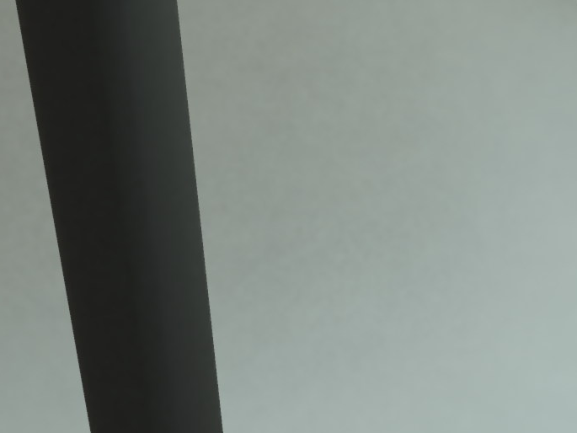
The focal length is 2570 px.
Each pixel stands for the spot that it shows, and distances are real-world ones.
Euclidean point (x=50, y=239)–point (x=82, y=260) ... 63 cm
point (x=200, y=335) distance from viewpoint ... 88 cm
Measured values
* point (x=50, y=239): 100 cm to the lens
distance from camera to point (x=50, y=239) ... 100 cm
